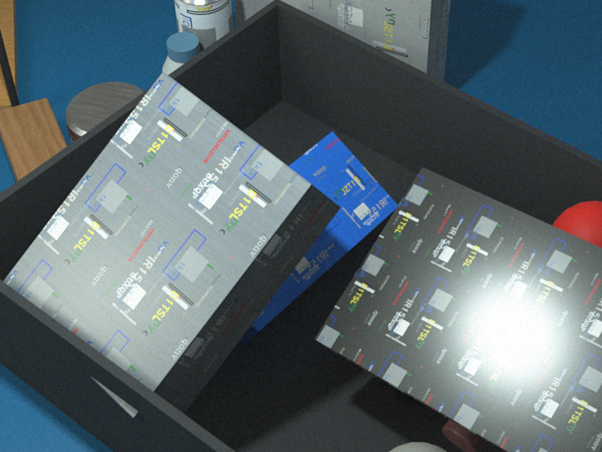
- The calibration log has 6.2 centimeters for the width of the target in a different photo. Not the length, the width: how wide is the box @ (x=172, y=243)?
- about 17.2 centimeters
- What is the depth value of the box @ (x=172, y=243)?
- about 87.1 centimeters
